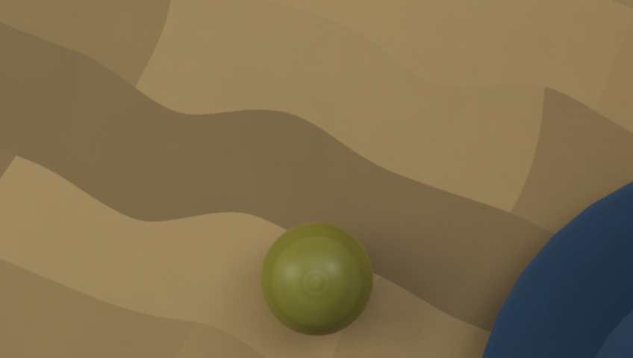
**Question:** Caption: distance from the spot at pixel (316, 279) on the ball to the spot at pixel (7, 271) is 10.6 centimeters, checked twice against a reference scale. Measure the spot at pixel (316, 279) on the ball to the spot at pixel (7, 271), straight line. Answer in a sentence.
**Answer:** The straight-line distance between the spot at pixel (316, 279) on the ball and the spot at pixel (7, 271) is 10.6 centimeters.

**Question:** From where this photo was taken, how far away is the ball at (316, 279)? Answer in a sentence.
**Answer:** The ball at (316, 279) is at a depth of 20.4 centimeters.

